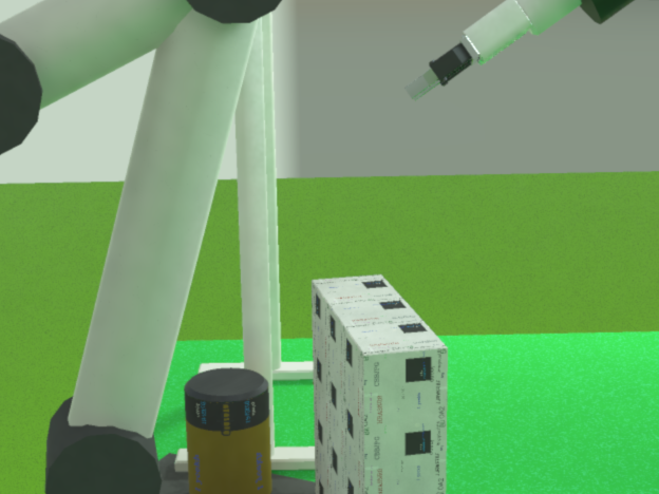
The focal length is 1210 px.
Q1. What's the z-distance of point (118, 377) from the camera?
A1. 33in

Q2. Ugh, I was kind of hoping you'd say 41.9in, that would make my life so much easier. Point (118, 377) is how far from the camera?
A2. 33in

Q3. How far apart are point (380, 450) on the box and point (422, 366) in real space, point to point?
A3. 2.6in

